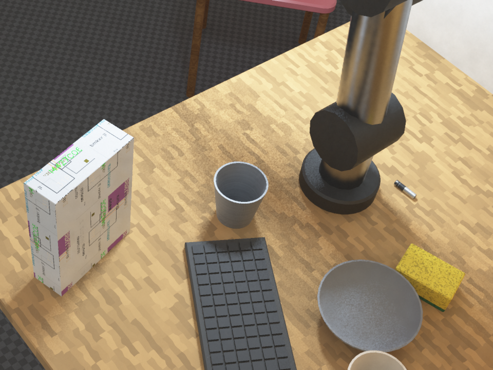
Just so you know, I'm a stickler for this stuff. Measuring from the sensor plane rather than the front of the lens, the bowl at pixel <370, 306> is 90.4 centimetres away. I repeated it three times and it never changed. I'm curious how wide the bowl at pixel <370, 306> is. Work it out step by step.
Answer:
Distance ≈ 90.4 cm (given)
Endpoints: (321, 282), (418, 330)
Span in the image = √((418 − 321)² + (330 − 282)²) = 108 px
Focal length ≈ 790 px
True span = distance × span in the image / focal length = 90.4 × 108 / 790 = 12.4 cm
